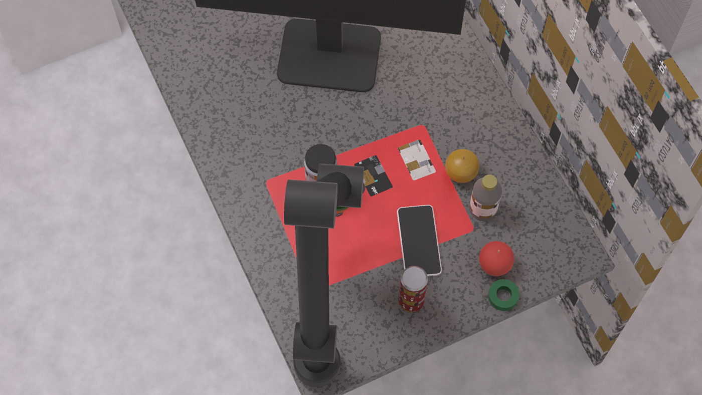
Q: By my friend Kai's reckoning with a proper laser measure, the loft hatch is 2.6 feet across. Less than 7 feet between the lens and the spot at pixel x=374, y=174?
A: no
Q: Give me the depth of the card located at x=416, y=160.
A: about 9 feet
